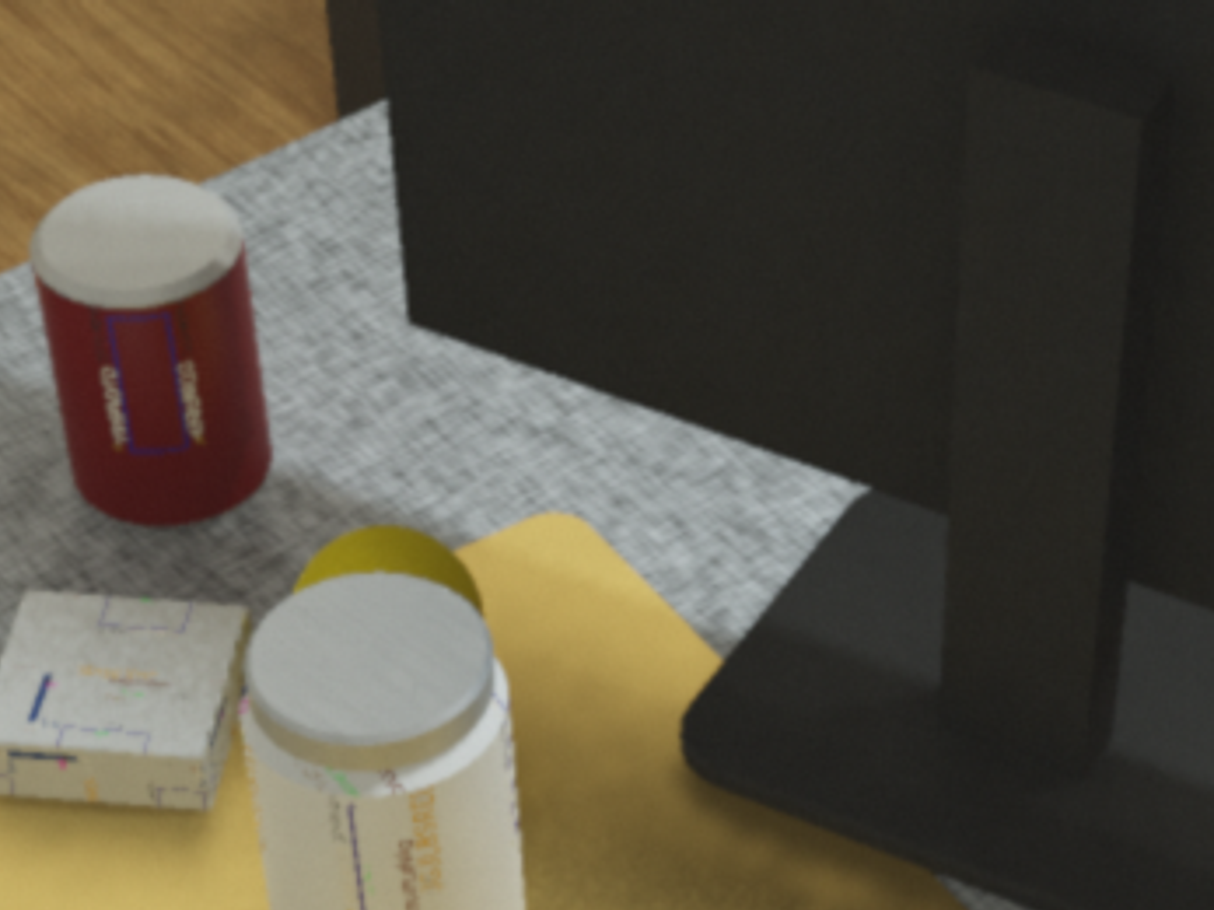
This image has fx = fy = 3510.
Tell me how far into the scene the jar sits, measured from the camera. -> 103 cm
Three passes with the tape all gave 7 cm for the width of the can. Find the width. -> 7 cm
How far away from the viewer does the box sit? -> 115 cm
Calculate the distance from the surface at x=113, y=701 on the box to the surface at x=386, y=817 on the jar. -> 19 cm
